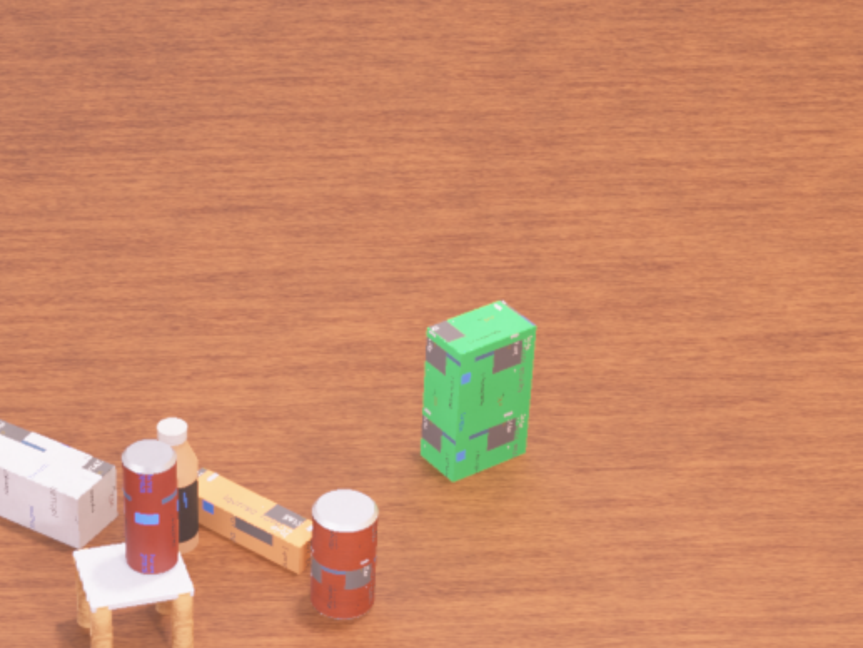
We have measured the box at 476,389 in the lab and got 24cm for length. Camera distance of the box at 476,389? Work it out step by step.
Physical size = 24.0 cm (given)
Opposite edges: (473, 472), (482, 307)
Size in pixels = sqrt((482 - 473)**2 + (472 - 307)**2) = 165 px
Focal length ~ 2390 px
Distance = focal length * physical size / size in pixels = 2390 * 24.0 / 165 = 347.6 cm
